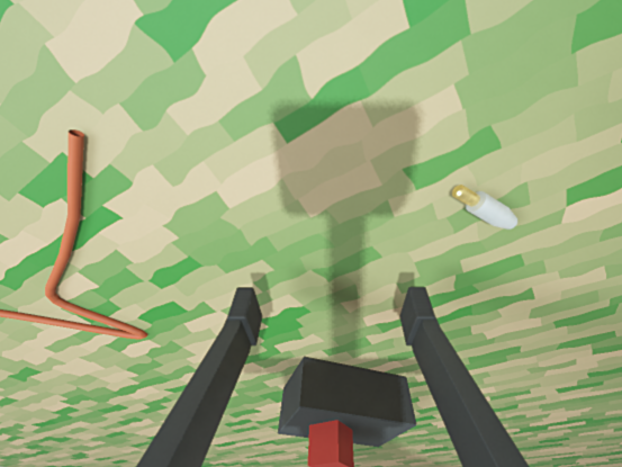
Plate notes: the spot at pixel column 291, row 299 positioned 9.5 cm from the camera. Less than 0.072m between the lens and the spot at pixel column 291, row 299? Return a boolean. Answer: false
